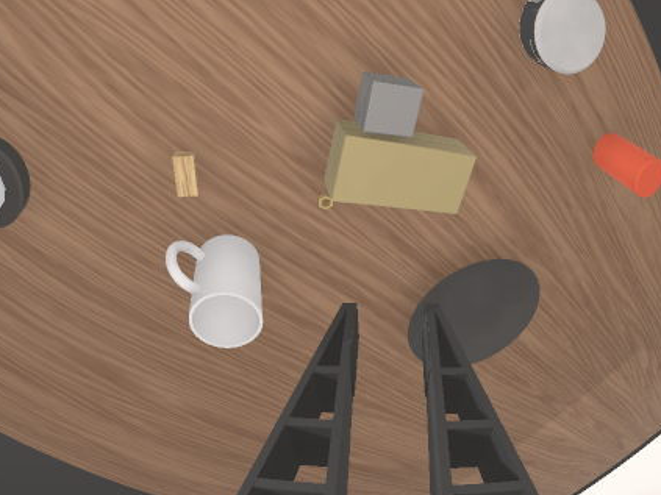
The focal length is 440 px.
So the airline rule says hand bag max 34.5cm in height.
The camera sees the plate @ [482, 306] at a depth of 53.5cm.
